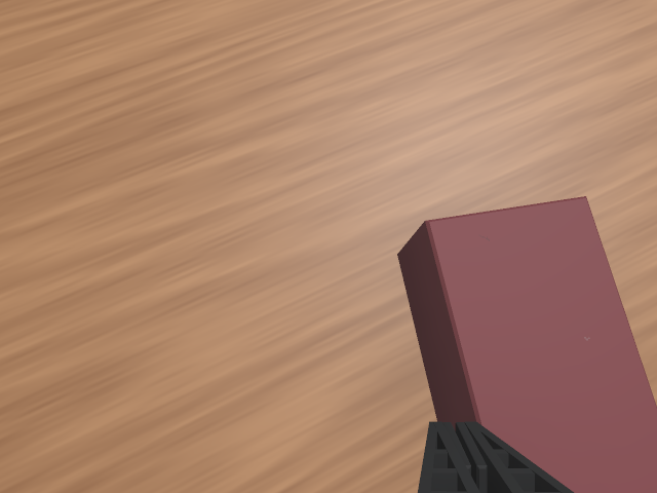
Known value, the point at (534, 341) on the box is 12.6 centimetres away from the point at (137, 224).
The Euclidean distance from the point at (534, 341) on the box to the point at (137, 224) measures 12.6 centimetres.
